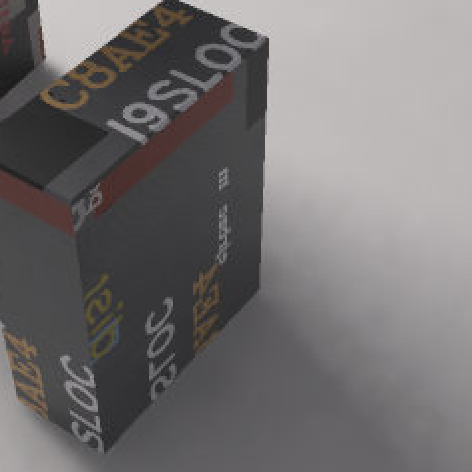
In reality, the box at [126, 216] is 9.3 centimeters wide.
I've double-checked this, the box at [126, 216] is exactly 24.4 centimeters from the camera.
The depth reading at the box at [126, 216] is 24.4 centimeters.
